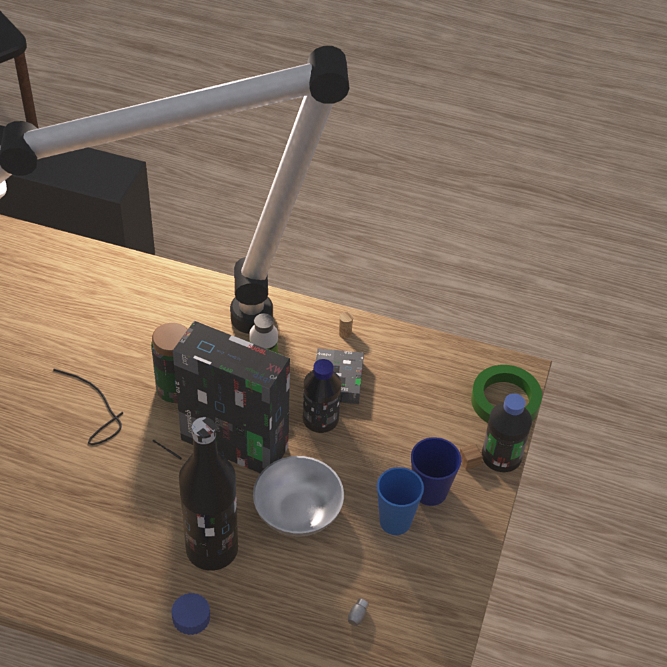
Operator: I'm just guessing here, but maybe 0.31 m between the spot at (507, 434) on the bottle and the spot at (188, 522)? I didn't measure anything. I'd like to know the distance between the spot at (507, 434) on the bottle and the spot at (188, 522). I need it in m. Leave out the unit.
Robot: 0.49
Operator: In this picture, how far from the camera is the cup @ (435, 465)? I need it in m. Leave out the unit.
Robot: 1.92
